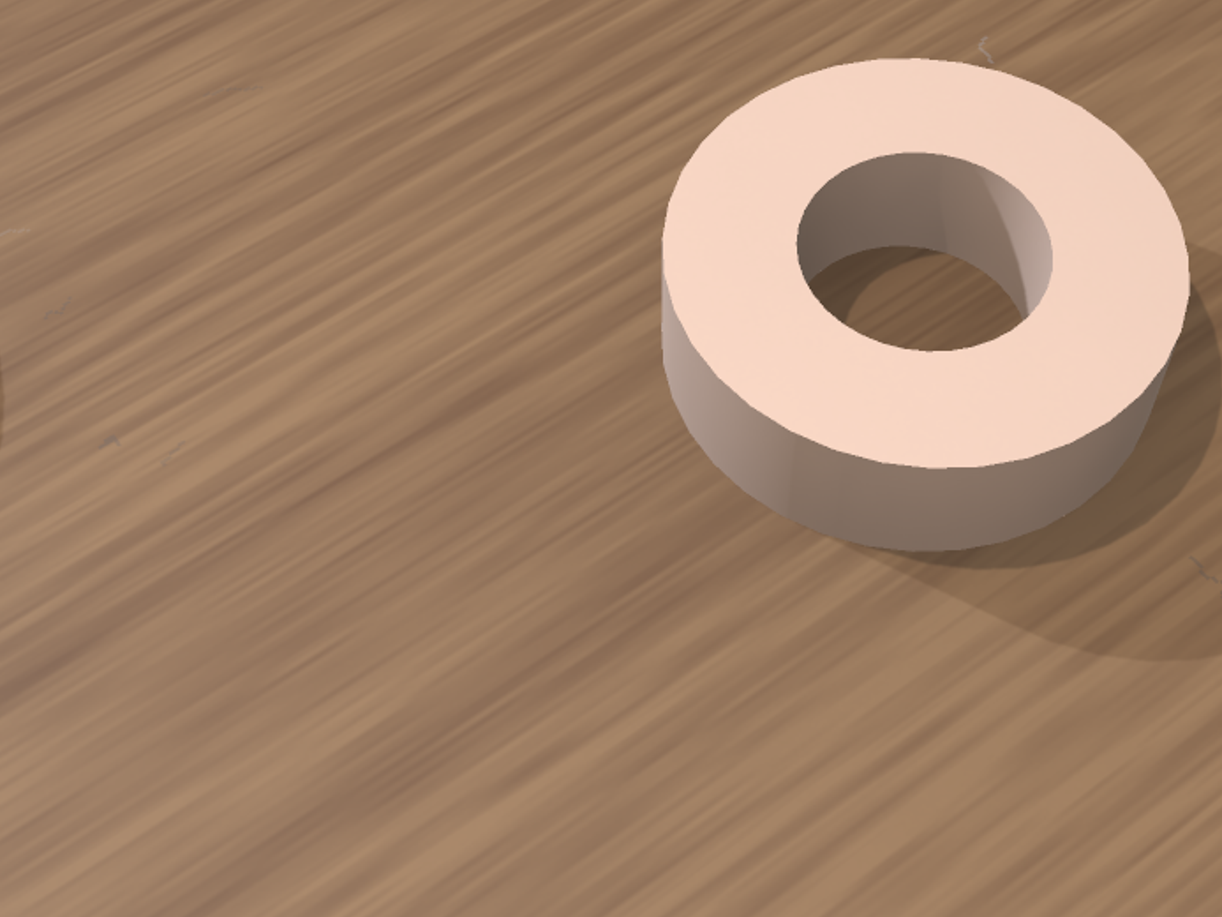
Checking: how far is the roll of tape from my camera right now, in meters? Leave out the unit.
0.235
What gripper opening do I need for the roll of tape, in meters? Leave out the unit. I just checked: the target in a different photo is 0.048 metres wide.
0.064
